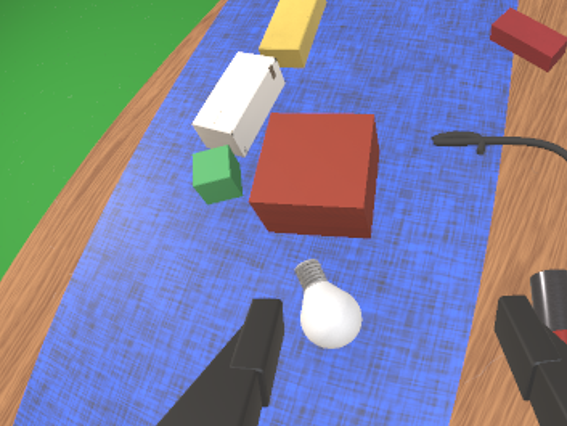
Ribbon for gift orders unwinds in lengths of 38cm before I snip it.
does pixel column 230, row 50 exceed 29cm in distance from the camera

Yep

